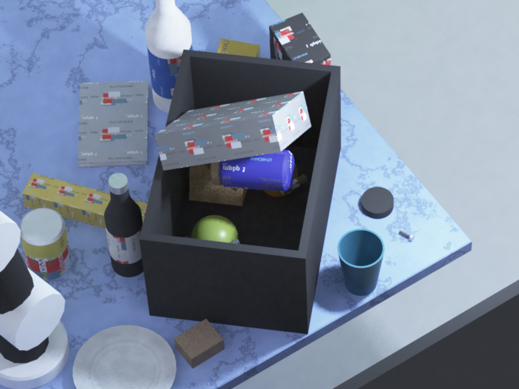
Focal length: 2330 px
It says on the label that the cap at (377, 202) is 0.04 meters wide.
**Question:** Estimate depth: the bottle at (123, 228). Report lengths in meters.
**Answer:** 2.78 meters

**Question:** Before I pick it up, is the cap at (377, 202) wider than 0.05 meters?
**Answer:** No

